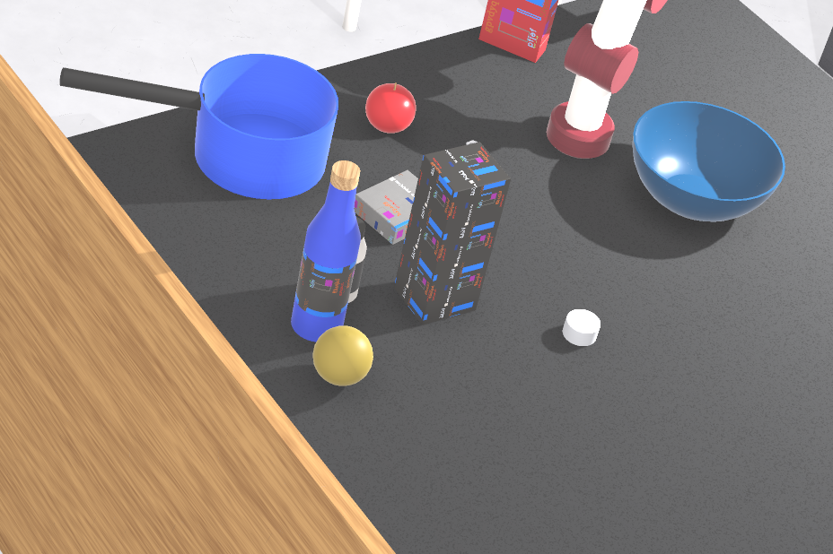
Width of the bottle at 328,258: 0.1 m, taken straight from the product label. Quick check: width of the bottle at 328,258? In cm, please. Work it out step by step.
Physical size: about 10.0 cm (as stated)
There's nothing to calculate: the width is 10.0 cm.
